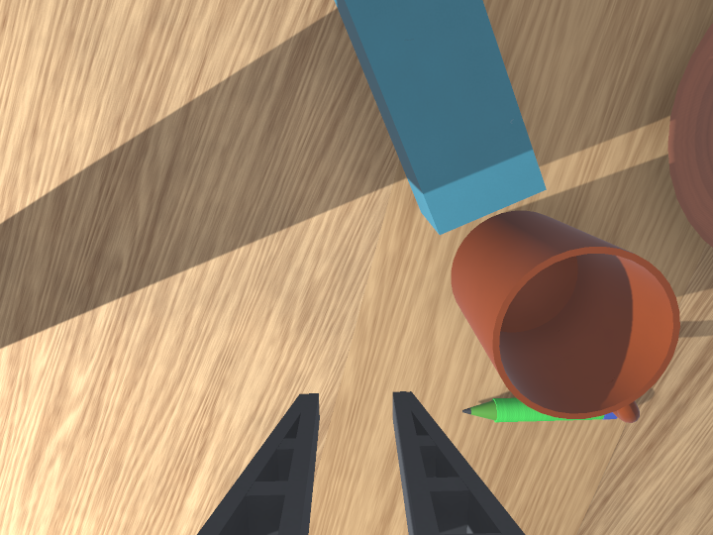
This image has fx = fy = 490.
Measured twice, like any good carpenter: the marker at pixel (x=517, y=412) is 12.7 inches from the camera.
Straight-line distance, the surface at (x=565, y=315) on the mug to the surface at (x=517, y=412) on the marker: 2.8 inches.
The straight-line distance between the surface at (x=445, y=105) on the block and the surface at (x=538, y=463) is 10.5 inches.
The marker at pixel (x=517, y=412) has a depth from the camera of 12.7 inches.
